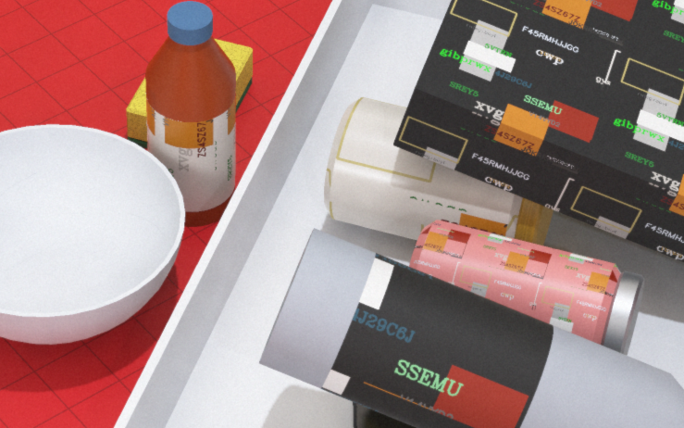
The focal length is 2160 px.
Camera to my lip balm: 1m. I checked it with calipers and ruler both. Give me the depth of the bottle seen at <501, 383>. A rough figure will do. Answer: Maybe 1.3m.
